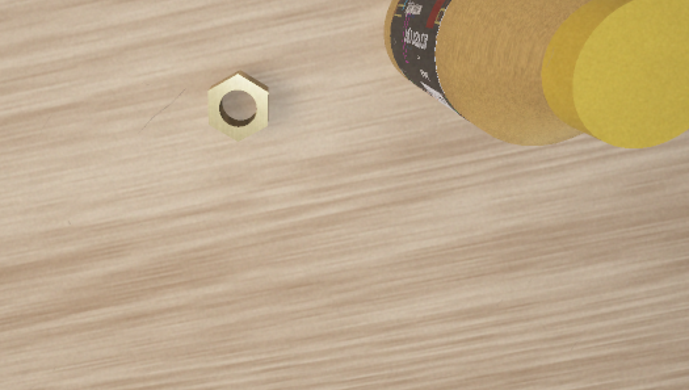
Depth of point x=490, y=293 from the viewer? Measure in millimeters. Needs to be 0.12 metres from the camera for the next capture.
289 mm
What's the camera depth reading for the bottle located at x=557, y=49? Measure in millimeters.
114 mm
